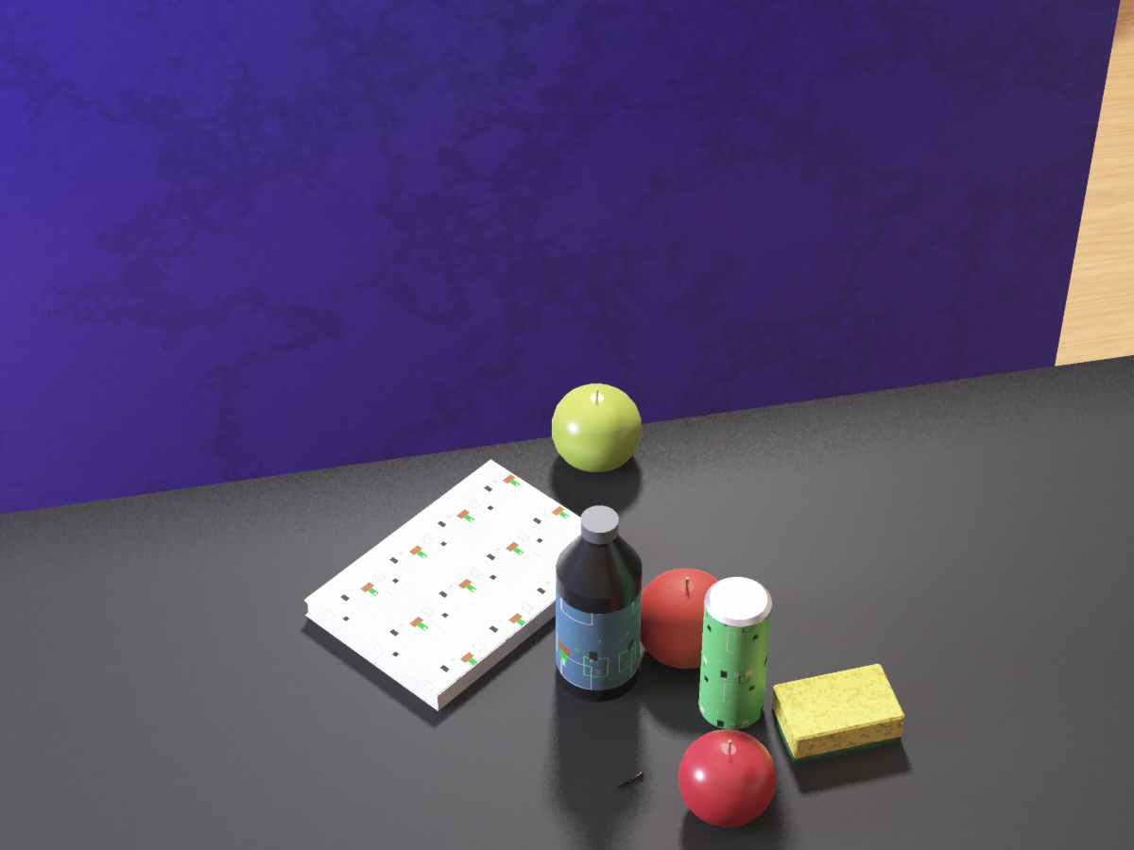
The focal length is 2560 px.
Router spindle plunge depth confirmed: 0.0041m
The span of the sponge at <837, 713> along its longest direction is 0.1m.
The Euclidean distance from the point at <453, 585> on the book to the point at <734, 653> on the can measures 0.28m.
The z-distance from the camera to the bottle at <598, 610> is 2.04m.
